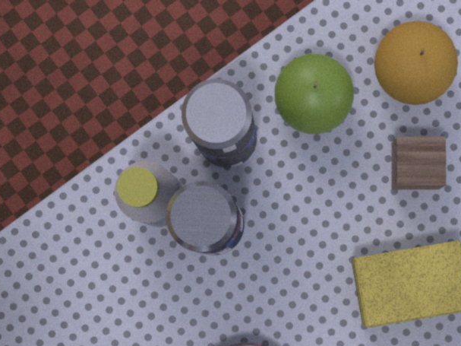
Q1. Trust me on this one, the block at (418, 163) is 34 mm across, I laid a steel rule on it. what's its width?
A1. 34 mm

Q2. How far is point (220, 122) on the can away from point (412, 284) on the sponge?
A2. 162 mm

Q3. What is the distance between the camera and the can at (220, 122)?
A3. 510 mm

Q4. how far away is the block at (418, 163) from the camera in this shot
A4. 578 mm

